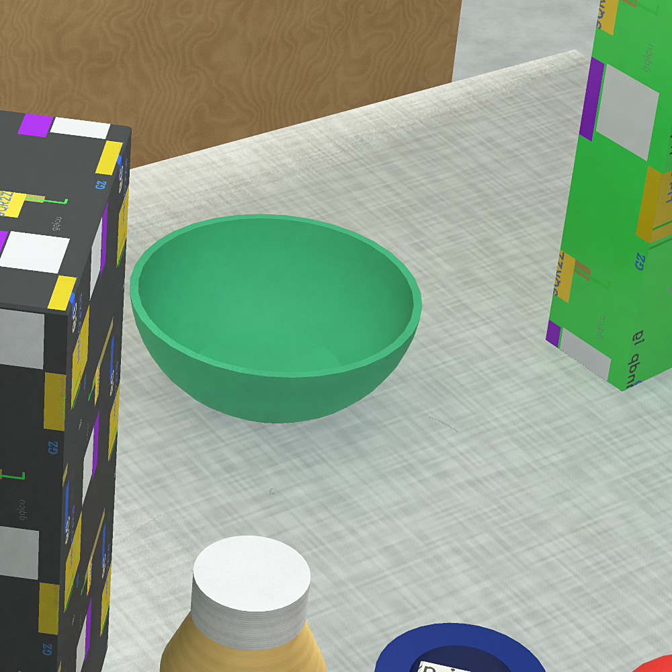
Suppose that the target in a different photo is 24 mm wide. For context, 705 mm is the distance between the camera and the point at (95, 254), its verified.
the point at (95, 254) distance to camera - 705 mm
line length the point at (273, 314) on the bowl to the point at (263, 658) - 326 mm
